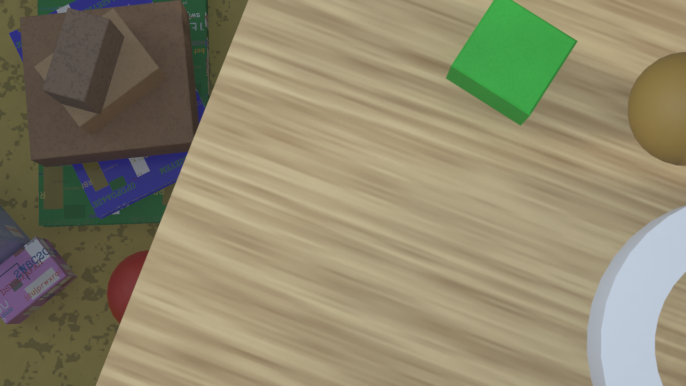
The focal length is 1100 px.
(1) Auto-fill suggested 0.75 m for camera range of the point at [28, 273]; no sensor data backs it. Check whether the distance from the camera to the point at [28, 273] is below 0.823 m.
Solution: Nope.
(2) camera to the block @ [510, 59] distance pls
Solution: The depth is 0.413 m.
